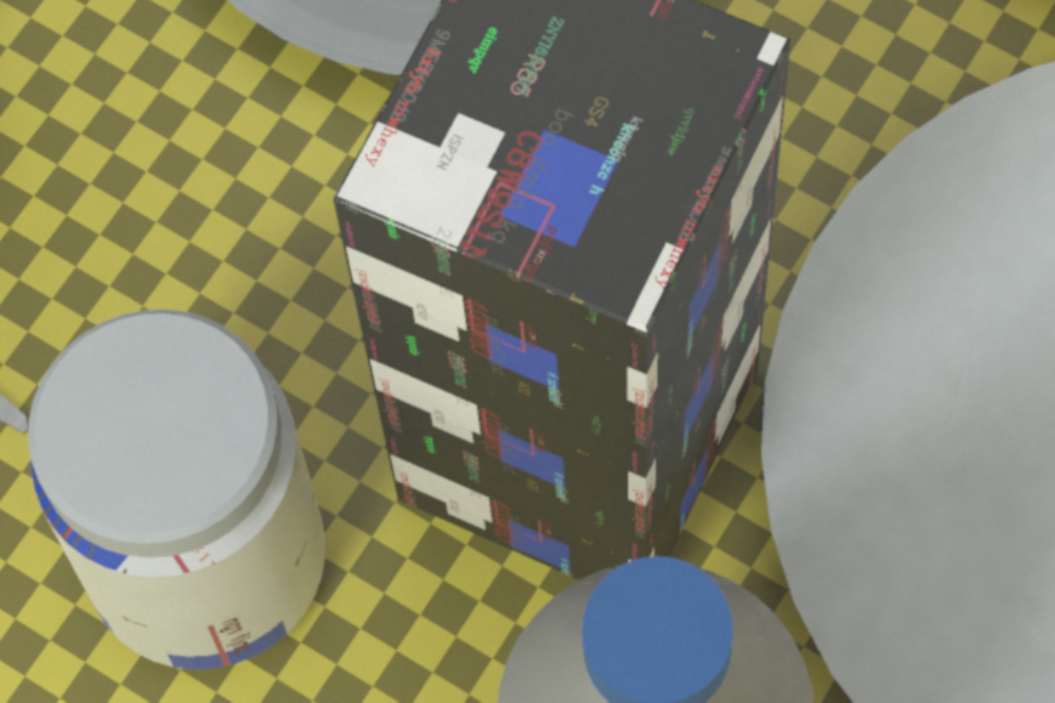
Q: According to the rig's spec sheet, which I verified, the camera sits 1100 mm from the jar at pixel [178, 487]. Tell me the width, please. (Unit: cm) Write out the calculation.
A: Depth = 110.0 cm (as stated)
Edges: (58, 537), (298, 441)
Size in pixels = sqrt((298 - 58)**2 + (537 - 441)**2) = 258 px
Focal length ~ 3110 px
Physical size = depth * size in pixels / focal length = 110.0 * 258 / 3110 = 9.1 cm
